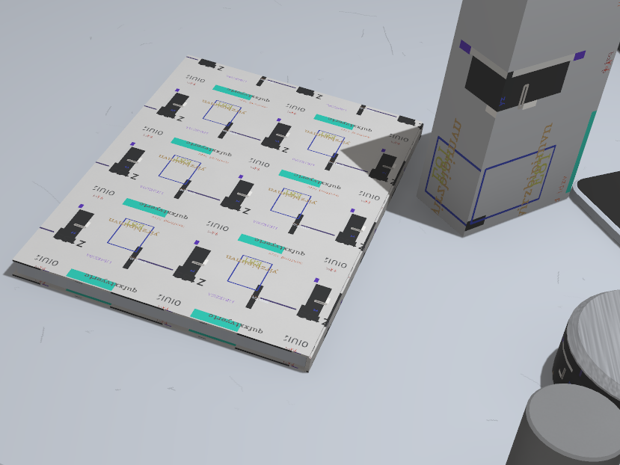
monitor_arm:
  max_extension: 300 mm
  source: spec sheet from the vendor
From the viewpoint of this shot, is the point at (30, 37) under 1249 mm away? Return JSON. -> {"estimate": true}
